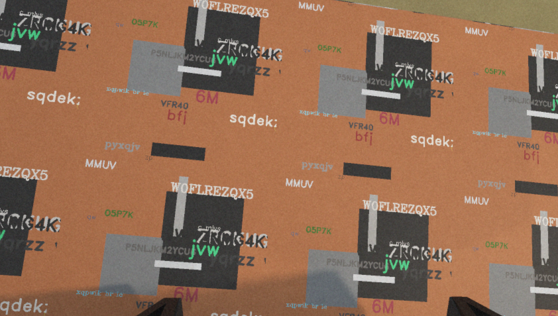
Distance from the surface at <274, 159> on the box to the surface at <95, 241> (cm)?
About 6.8 cm

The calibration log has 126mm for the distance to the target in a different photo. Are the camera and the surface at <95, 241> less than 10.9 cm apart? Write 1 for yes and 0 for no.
0

